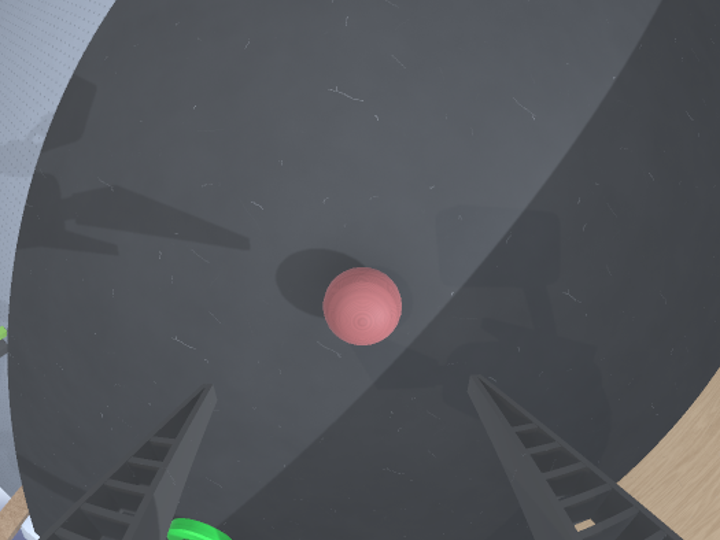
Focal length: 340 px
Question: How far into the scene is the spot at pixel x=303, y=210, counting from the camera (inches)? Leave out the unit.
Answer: 8

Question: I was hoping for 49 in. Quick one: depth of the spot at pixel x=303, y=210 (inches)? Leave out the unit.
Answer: 8

